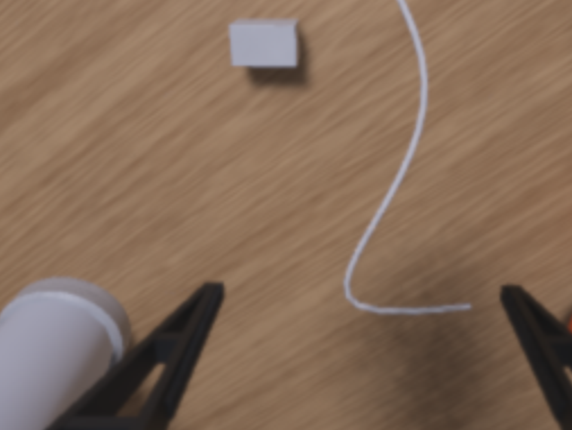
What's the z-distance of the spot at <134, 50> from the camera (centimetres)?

31.6

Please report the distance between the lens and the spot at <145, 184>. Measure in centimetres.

36.1

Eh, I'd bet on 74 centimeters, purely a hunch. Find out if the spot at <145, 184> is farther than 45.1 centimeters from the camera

no

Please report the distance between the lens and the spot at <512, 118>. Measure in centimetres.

31.4

